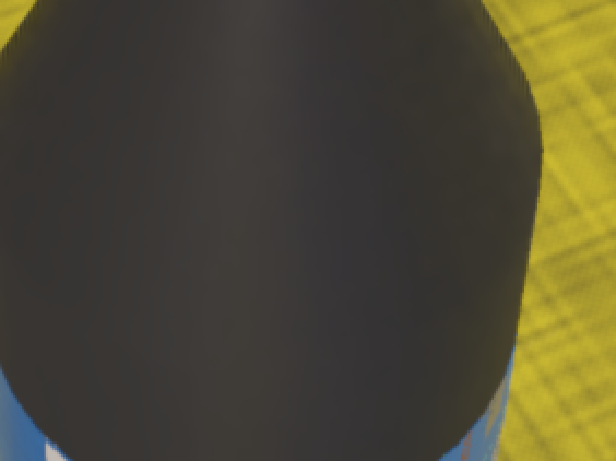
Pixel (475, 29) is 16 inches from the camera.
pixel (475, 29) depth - 16 inches
